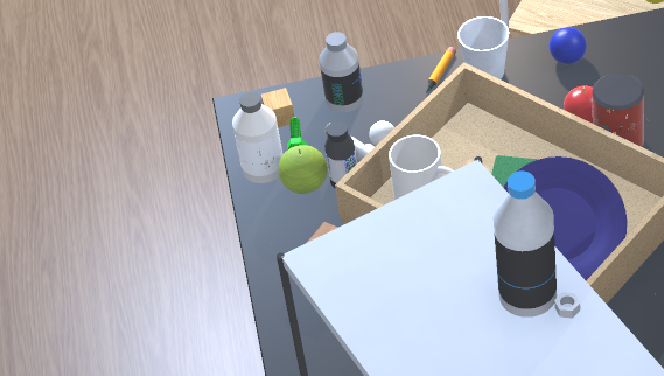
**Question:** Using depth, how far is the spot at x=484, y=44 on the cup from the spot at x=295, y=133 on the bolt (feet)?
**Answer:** 1.1 ft

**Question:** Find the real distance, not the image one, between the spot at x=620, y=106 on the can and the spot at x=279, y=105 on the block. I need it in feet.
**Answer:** 1.7 ft

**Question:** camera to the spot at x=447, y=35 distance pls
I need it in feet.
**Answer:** 13.6 ft

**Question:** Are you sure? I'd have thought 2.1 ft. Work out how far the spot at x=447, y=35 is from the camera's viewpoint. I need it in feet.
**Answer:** 13.6 ft

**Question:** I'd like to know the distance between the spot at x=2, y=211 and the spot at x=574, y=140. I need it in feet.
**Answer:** 4.9 ft

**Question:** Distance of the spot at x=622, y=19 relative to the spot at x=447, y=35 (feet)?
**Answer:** 3.7 ft

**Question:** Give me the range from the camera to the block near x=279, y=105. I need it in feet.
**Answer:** 9.6 ft

